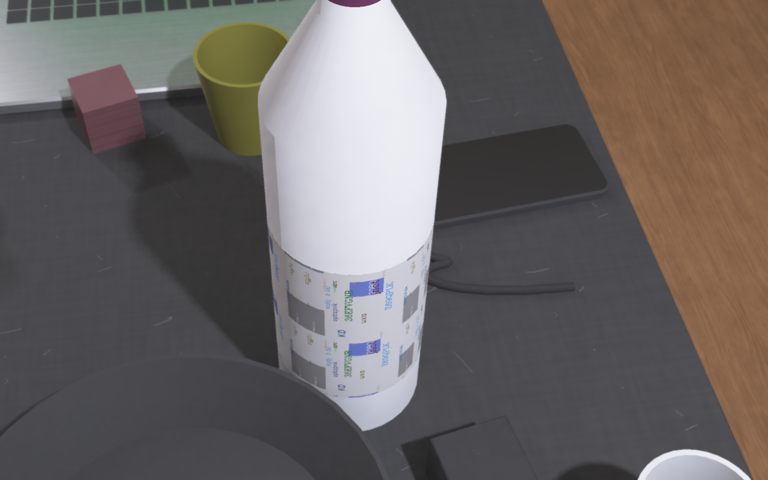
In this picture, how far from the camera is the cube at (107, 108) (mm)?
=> 747 mm
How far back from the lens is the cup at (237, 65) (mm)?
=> 776 mm
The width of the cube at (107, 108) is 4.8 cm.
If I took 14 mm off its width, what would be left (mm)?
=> 34 mm
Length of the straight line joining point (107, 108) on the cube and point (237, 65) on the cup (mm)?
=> 103 mm
